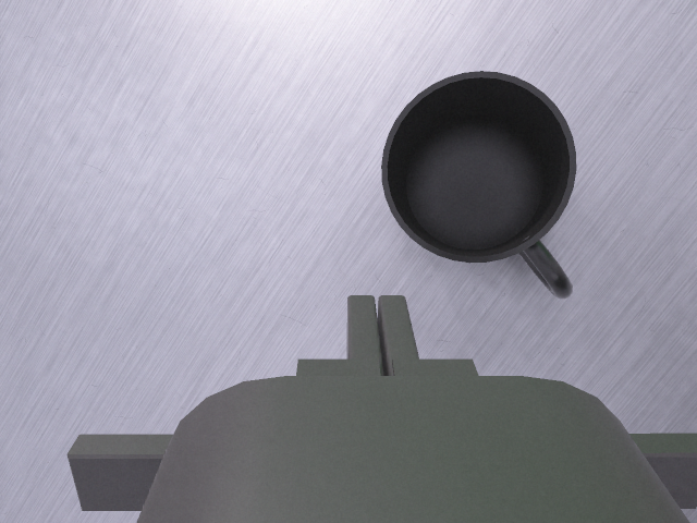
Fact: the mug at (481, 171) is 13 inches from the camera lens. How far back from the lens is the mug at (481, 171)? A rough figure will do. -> 13 inches
